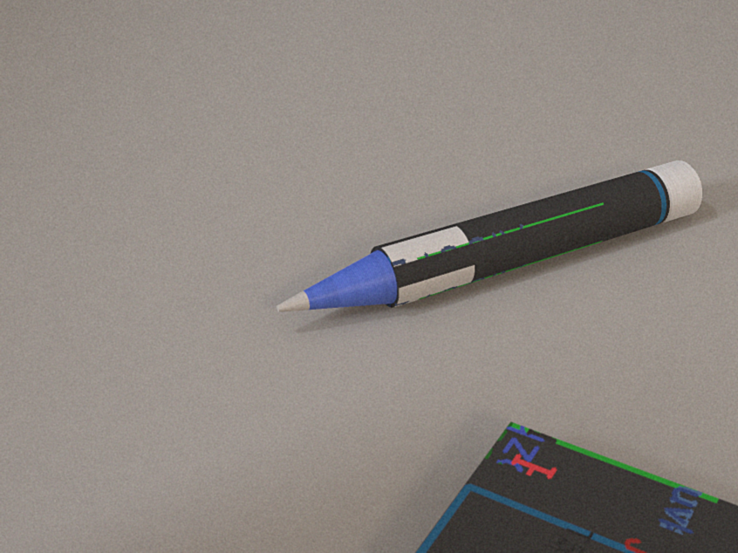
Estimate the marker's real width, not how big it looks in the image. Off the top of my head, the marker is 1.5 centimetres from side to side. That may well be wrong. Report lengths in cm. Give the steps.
Distance from the camera ≈ 32.9 cm
Edges: (479, 216), (497, 273)
Span in pixels = √((497 - 479)² + (273 - 216)²) = 60 px
Focal length ≈ 1130 px
Actual span = distance from the camera × span in pixels / focal length = 32.9 × 60 / 1130 = 1.7 cm
